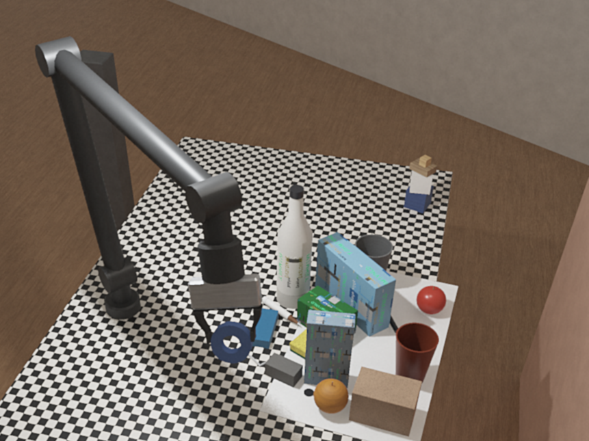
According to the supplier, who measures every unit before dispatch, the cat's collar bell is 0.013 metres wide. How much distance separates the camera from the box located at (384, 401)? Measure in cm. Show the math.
Real span ≈ 11.9 cm
Edges: (352, 393), (415, 409)
Span in pixels = √((415 - 352)² + (409 - 393)²) = 65 px
Focal length ≈ 740 px
Distance = focal length × real span / span in pixels = 740 × 11.9 / 65 = 135.5 cm
